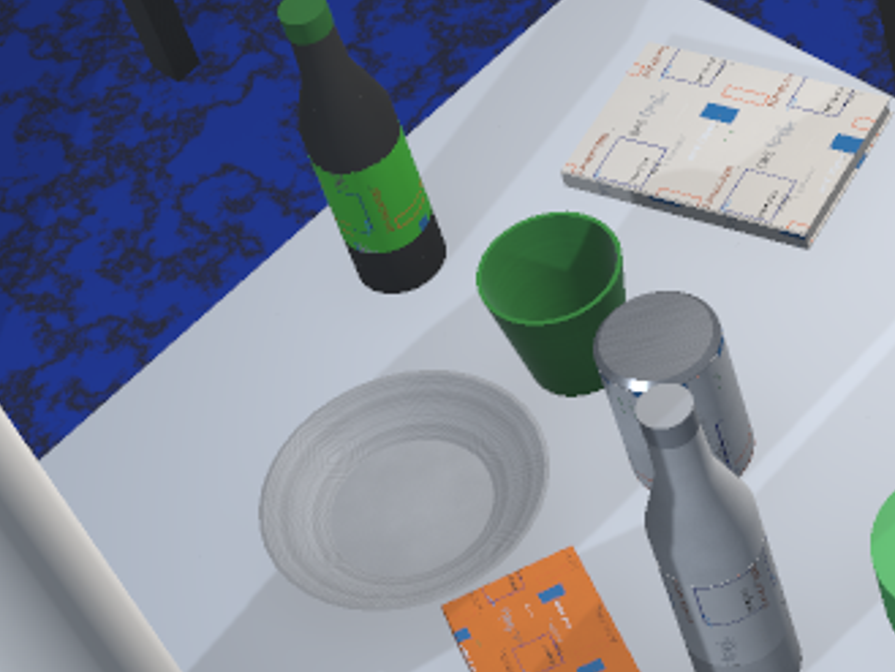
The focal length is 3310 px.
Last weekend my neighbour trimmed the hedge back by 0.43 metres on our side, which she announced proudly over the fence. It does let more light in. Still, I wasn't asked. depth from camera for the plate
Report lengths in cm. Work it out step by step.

Real span: about 17.9 cm
Opposite edges: (261, 538), (545, 443)
Span in pixels = sqrt((545 - 261)^2 + (538 - 443)^2) = 299 px
Distance from the camera = focal length * real span / span in pixels = 3310 * 17.9 / 299 = 198.2 cm
